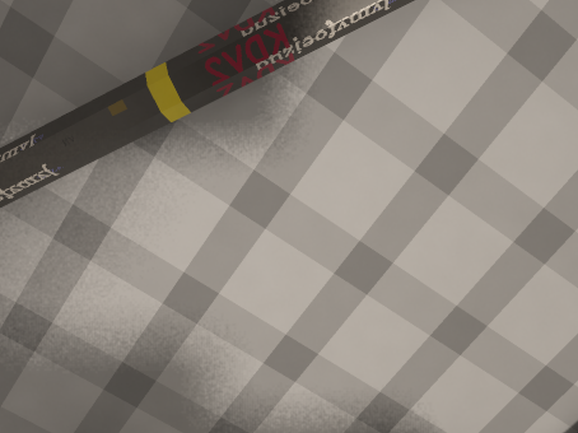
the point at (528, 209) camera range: 0.09 metres
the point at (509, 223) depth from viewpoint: 0.09 metres
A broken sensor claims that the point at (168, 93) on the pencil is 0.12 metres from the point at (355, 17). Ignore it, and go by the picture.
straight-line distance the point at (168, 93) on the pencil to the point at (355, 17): 0.03 metres
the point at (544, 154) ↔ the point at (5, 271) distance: 0.09 metres
